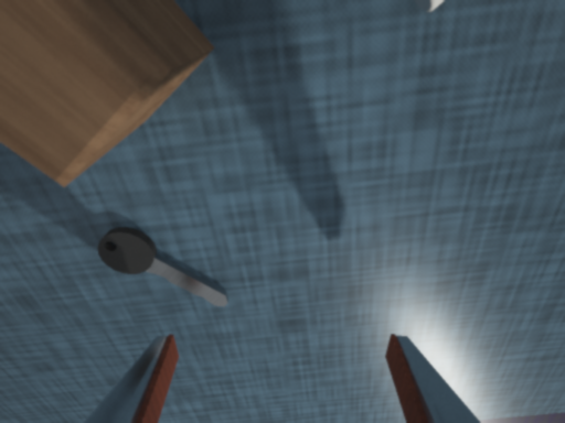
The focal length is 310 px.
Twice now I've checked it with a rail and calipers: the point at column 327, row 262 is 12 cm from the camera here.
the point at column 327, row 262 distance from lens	12 cm
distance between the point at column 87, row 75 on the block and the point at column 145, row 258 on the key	8 cm
